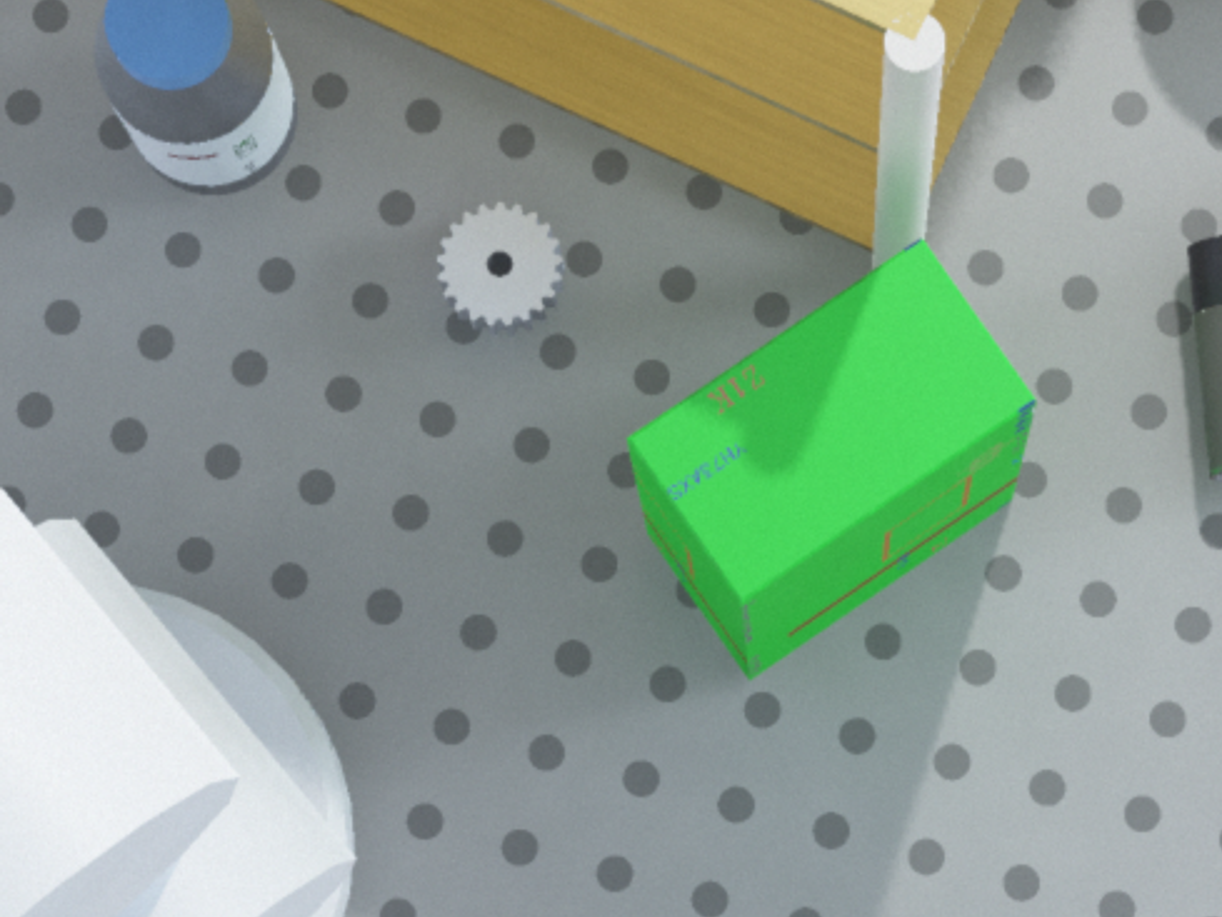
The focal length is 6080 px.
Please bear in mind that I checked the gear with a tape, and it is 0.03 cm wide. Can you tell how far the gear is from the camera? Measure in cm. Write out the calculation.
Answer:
0.03 cm can't be right, so I'll go by the picture.
Real span ≈ 3.2 cm
Edges: (441, 269), (563, 269)
Apparent span = 563 - 441 = 122 px
Distance from the camera = focal length * real span / apparent span = 6080 * 3.2 / 122 = 159.5 cm
